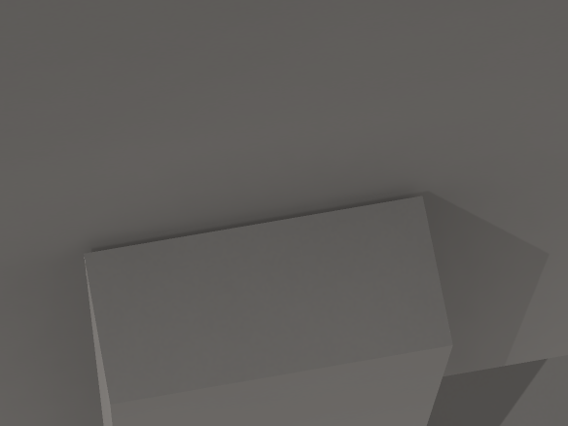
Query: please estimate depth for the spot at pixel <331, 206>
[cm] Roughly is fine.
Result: The spot at pixel <331, 206> sits about 53cm away.
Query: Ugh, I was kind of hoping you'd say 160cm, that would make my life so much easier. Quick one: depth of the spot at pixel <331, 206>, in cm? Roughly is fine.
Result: 53cm from the camera.
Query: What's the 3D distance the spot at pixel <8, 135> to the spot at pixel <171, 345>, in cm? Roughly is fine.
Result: About 7cm, straight-line.
